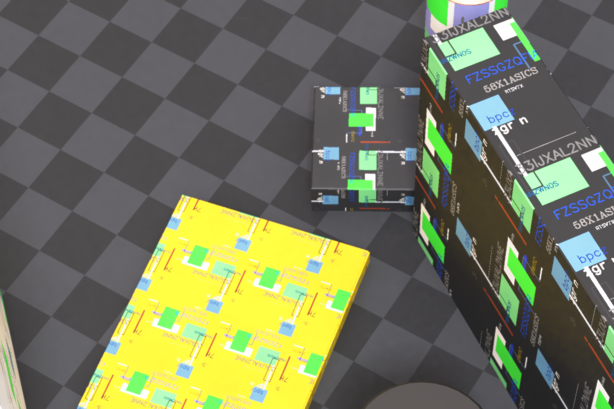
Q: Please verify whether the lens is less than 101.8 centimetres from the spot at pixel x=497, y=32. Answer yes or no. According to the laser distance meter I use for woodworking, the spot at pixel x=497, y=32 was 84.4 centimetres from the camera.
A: Yes
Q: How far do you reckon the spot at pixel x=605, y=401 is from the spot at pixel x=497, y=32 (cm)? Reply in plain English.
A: Measured point to point, the spot at pixel x=605, y=401 and the spot at pixel x=497, y=32 are 17.8 centimetres apart.
